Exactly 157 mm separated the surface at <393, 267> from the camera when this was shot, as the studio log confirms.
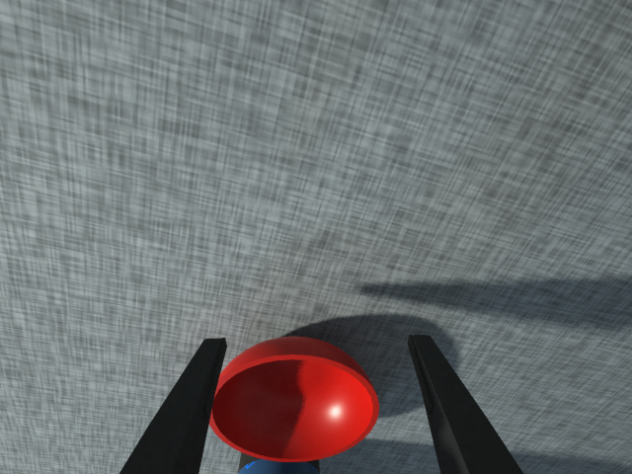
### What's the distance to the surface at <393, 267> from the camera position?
157 mm

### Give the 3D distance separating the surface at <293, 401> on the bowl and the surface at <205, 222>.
116 mm

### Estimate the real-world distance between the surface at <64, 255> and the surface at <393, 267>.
144 mm

